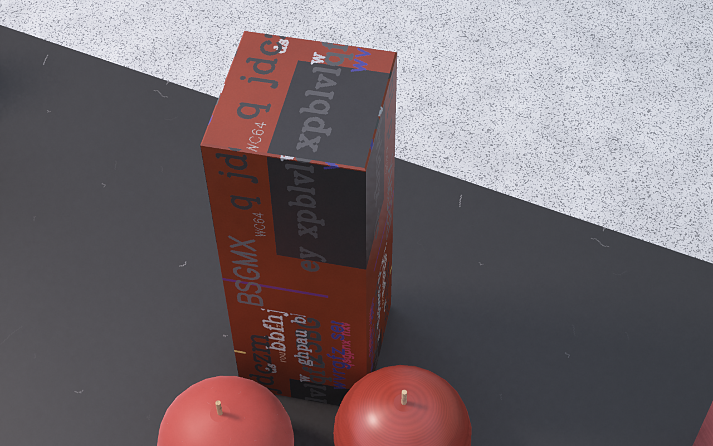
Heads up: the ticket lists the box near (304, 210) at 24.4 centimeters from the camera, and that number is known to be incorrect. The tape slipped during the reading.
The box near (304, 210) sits 52.2 centimeters from the camera.
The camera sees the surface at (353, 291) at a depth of 56.3 centimeters.
